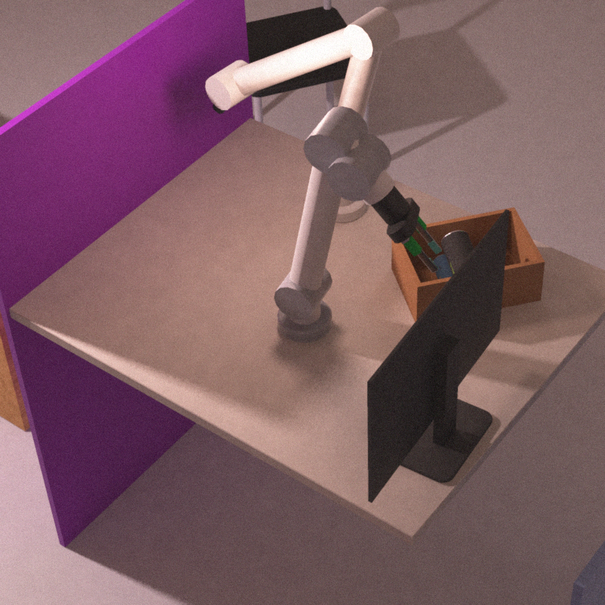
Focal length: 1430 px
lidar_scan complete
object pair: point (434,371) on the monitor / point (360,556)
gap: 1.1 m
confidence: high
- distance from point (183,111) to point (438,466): 1.09 m
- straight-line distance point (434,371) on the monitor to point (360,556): 1.1 m
